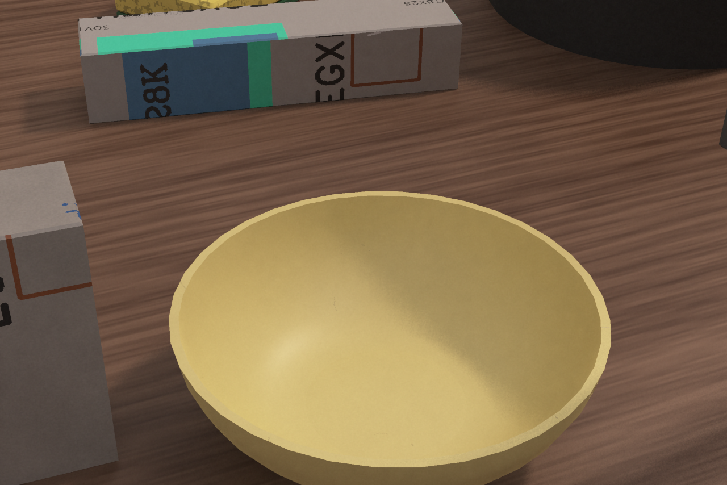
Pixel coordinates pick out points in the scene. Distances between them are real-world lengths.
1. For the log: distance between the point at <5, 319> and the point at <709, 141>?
Around 35.3 centimeters.
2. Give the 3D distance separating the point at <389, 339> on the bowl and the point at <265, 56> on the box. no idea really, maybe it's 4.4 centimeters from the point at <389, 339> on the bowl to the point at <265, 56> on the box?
19.3 centimeters or so.
